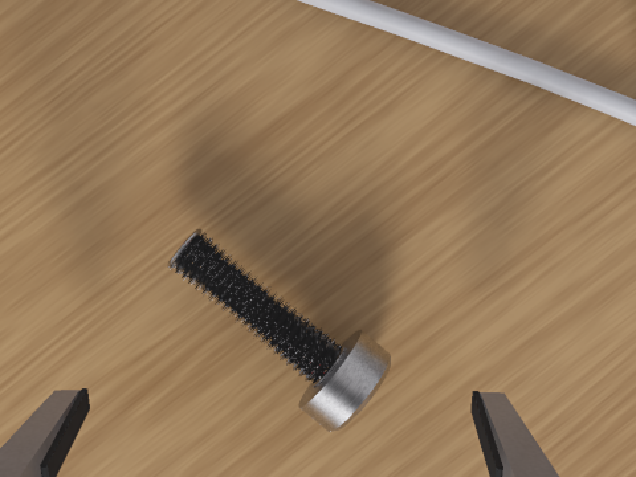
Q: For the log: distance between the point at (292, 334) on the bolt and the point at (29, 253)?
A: 6.8 cm
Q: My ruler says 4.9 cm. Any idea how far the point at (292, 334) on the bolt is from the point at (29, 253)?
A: 4.9 cm
